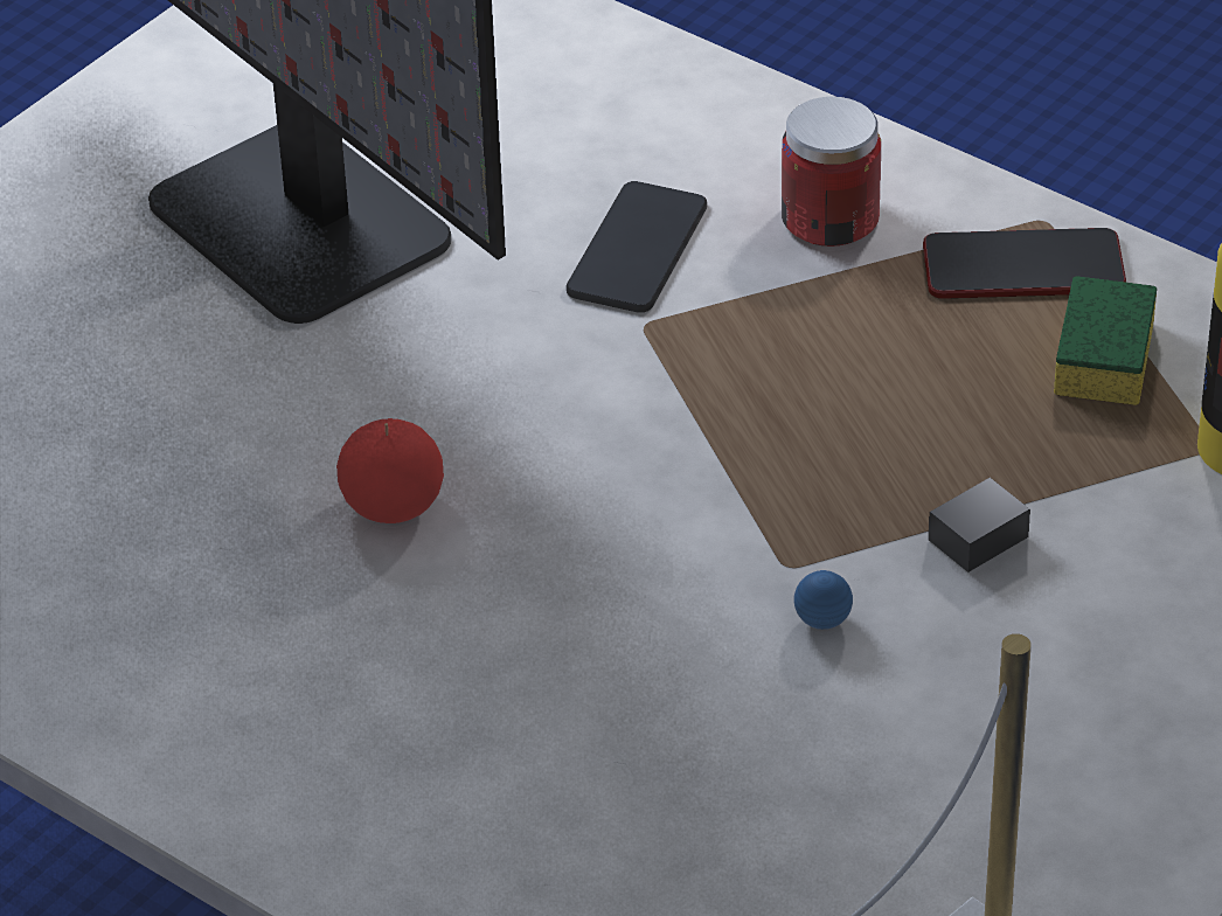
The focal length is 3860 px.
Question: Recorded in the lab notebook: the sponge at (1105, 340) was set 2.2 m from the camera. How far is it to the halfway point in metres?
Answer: 1.1 m.

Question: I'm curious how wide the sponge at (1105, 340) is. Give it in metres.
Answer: 0.05 m.

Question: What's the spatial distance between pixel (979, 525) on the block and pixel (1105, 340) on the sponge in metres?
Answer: 0.17 m.

